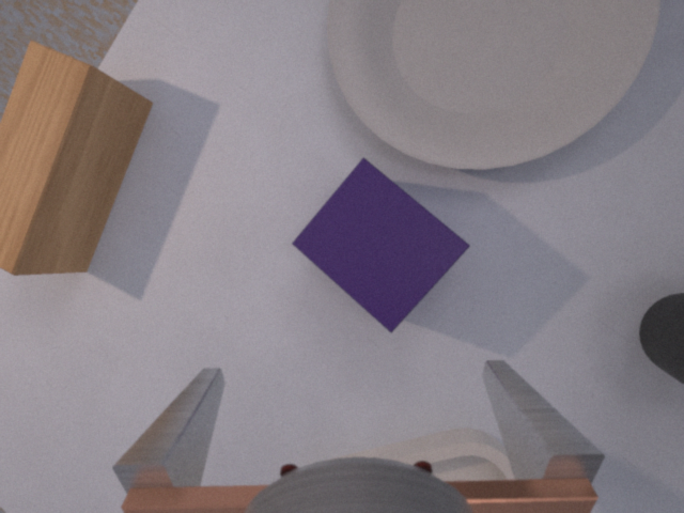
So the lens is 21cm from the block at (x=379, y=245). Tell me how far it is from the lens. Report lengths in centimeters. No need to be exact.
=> 21cm.
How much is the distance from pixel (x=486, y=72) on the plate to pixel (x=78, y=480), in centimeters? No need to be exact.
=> I get 45cm.
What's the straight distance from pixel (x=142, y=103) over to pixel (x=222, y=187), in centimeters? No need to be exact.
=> Straight line: 9cm.
